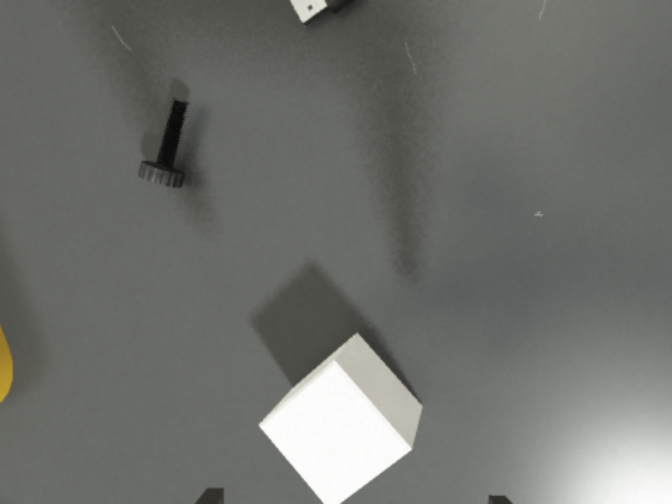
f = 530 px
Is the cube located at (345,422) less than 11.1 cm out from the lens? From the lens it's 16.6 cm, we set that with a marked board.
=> No
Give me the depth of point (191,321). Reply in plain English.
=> Depth: 21.6 cm.
